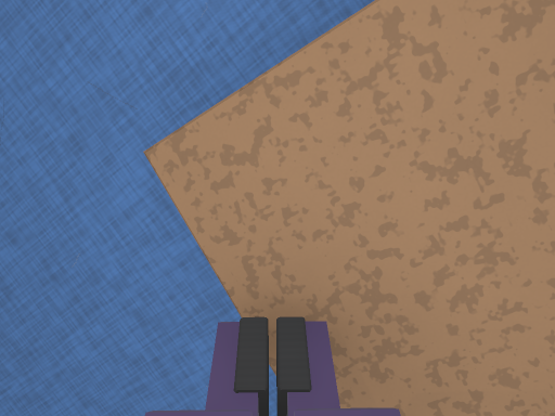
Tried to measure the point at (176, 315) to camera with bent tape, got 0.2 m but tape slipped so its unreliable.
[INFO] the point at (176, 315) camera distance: 0.17 m
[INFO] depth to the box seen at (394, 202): 0.1 m
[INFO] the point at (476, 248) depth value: 0.1 m
